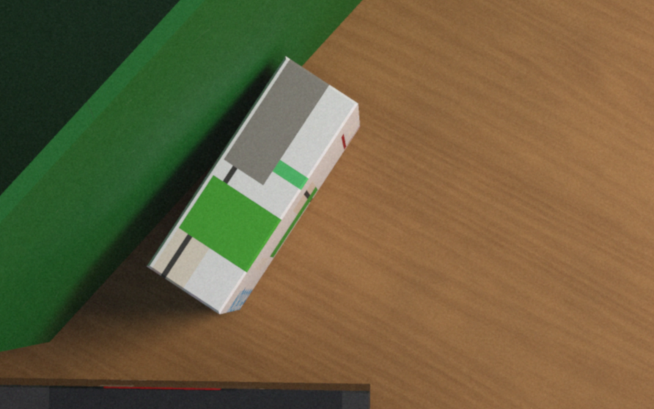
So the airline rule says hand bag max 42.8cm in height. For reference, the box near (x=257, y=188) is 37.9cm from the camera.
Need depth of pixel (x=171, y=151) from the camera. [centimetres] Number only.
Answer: 36.6
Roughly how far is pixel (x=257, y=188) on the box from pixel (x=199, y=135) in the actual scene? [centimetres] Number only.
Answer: 2
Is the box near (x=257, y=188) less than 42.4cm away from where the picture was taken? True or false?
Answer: true
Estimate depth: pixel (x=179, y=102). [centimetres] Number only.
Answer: 32.8
